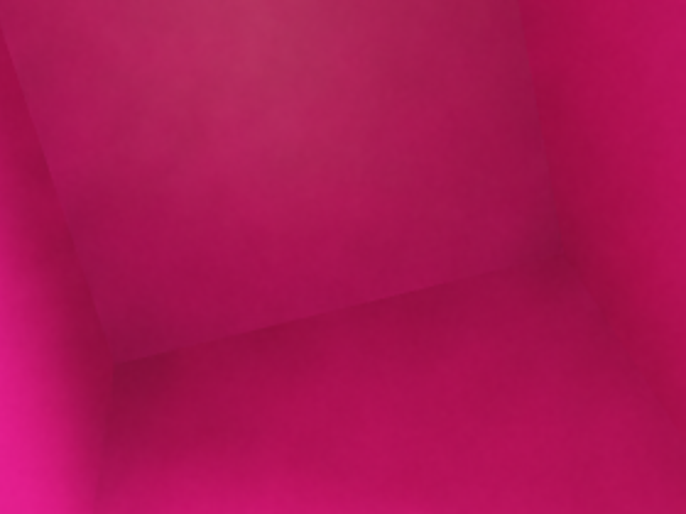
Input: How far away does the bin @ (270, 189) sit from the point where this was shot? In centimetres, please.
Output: 17.5 cm.
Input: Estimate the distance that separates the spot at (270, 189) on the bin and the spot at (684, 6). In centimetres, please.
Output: 8.3 cm.
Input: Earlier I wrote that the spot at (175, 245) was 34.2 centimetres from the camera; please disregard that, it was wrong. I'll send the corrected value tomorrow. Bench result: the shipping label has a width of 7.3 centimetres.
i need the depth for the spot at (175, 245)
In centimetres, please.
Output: 17.6 cm.
